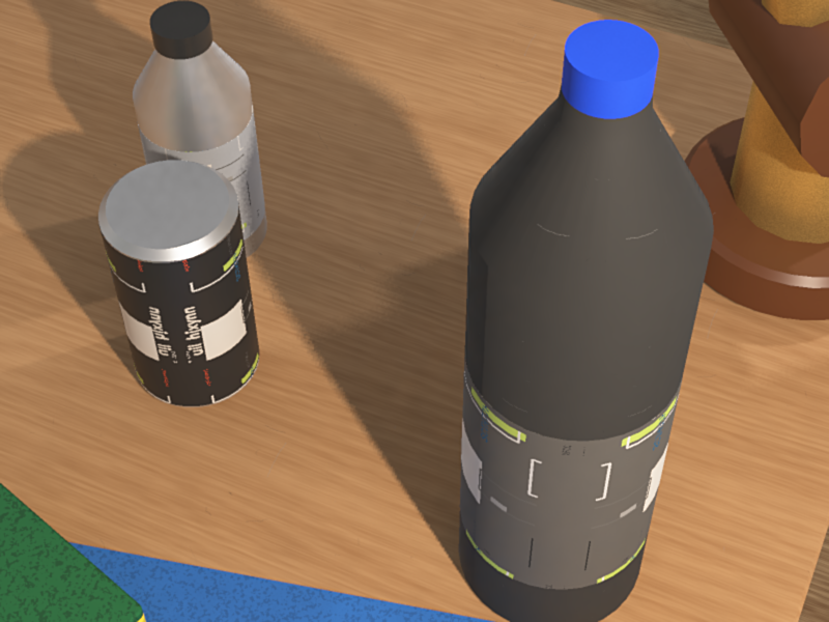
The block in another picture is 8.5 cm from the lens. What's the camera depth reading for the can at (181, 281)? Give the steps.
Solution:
True size ≈ 6.3 cm
Opposite edges: (119, 299), (246, 267)
Apparent size = √((246 − 119)² + (299 − 267)²) = 131 px
Focal length ≈ 1480 px
Depth = focal length × true size ÷ apparent size = 1480 × 6.3 ÷ 131 = 71.2 cm
